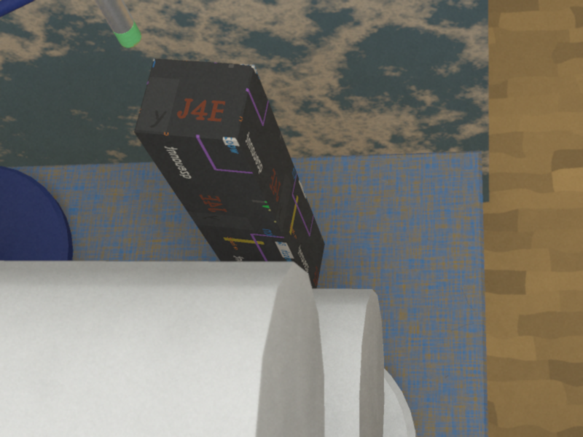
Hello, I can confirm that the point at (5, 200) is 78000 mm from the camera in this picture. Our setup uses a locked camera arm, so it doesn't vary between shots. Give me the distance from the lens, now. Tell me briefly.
I think there's been a mix-up: it looks like 657 mm, not 78000 mm.
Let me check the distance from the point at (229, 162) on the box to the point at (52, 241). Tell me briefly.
Roughly 234 mm in a straight line.
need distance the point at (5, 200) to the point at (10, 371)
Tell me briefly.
~445 mm
